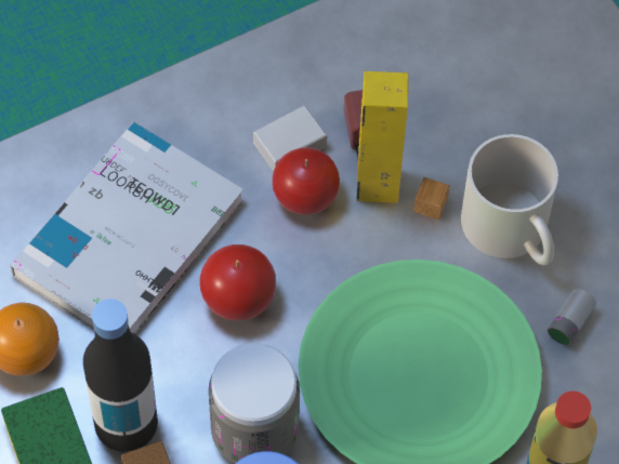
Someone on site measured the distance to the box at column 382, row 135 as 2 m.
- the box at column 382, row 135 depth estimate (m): 2
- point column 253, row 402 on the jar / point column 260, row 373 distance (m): 0.03
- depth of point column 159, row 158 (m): 2.1
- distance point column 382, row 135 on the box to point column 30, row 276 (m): 0.36
